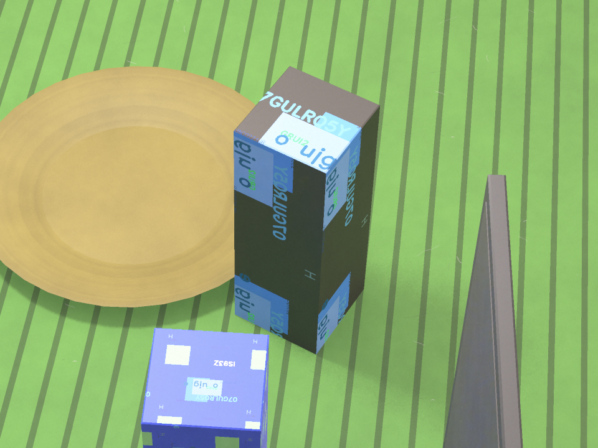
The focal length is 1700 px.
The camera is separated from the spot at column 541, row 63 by 1438 mm.
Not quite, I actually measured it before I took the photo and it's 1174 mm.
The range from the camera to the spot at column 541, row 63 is 1174 mm.
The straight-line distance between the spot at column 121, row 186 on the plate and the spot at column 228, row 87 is 103 mm.
